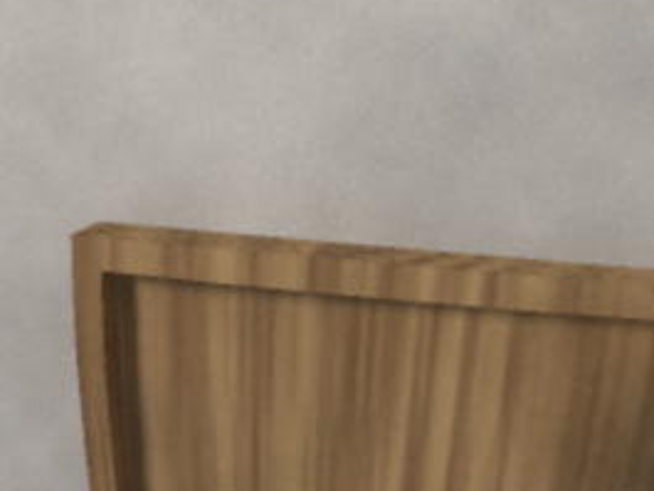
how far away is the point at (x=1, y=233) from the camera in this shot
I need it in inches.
The depth is 5.6 inches.
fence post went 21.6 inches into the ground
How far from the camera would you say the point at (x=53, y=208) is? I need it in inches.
I'd say 5.5 inches.
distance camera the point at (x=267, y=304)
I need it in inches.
The point at (x=267, y=304) sits about 5.3 inches away.
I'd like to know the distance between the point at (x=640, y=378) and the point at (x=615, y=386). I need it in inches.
~0.2 inches
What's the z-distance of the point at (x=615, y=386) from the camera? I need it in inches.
Looks like 5.1 inches.
